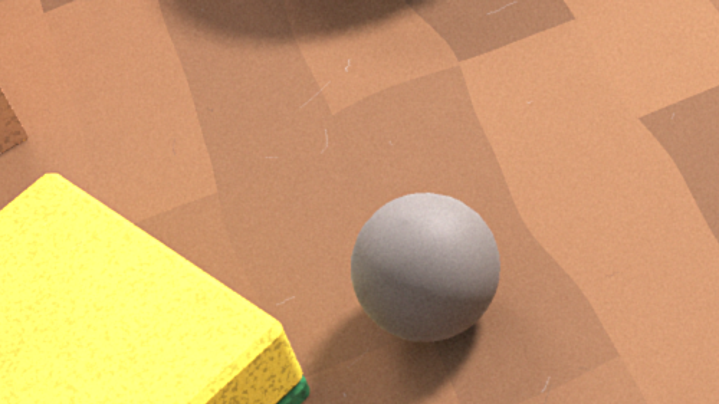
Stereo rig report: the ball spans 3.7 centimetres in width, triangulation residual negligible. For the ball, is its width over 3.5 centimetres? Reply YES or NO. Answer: YES
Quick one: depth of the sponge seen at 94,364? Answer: ~38.7 centimetres
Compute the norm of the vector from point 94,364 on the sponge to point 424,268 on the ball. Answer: ~8.8 centimetres
